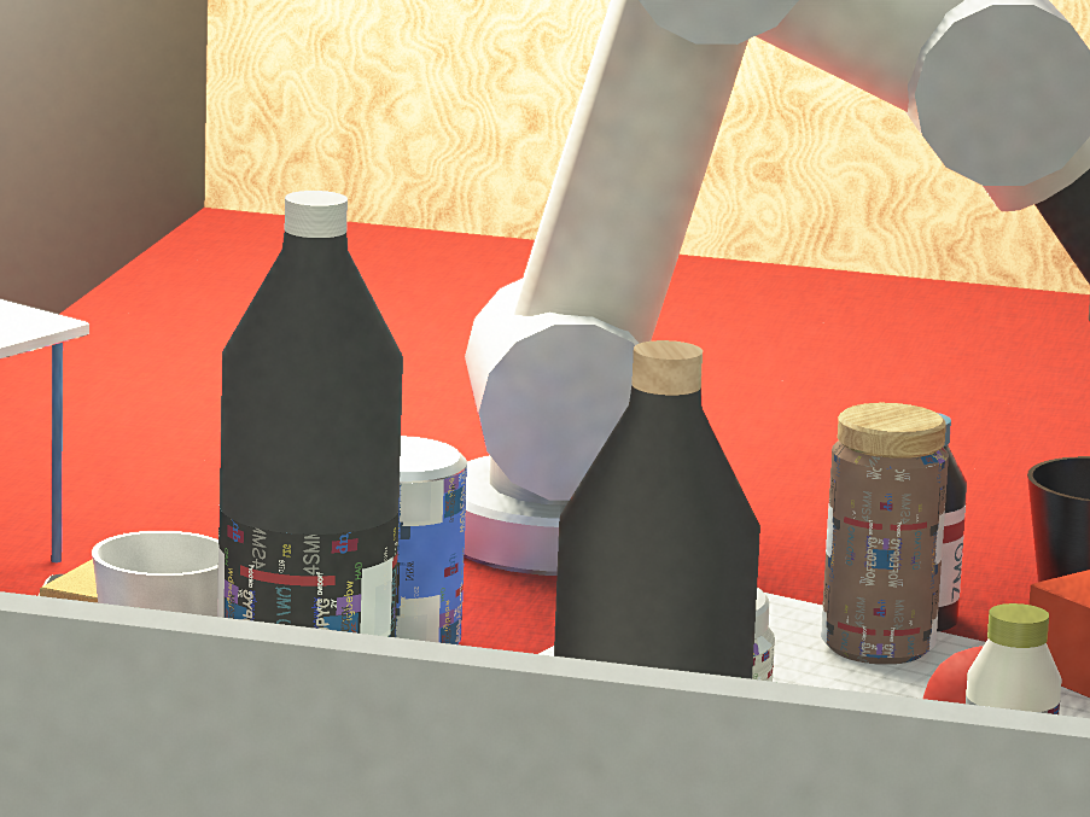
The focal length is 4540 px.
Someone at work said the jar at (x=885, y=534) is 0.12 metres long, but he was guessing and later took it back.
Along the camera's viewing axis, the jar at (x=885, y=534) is 2.48 metres out.
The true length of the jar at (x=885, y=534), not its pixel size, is 0.14 metres.
